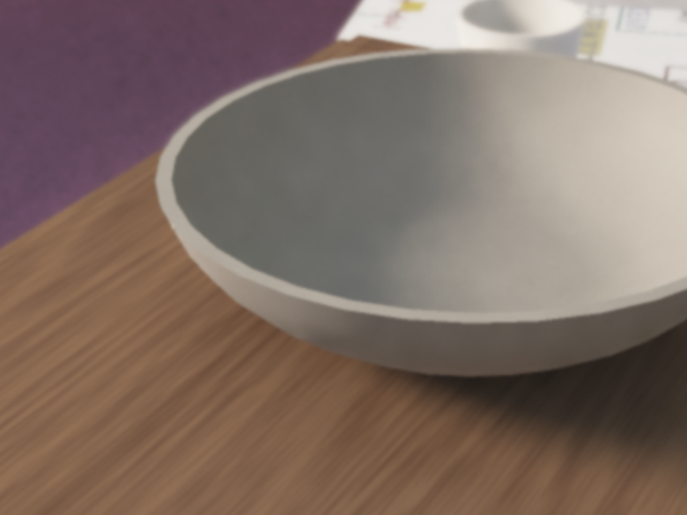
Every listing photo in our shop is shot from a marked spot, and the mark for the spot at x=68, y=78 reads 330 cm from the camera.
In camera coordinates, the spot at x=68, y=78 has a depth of 330 cm.
